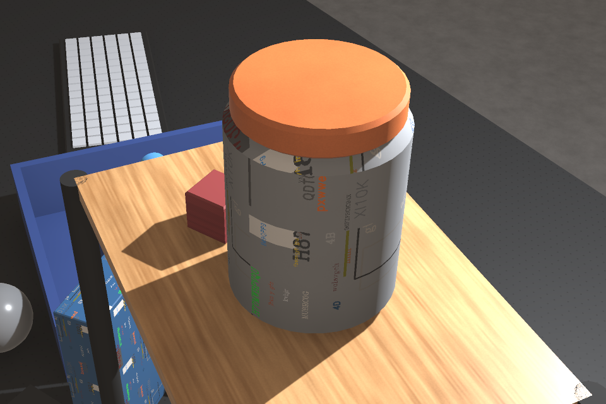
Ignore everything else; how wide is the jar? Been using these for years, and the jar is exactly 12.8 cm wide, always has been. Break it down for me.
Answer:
True size = 12.8 cm (your figure)
There's nothing to calculate: the width is 12.8 cm.
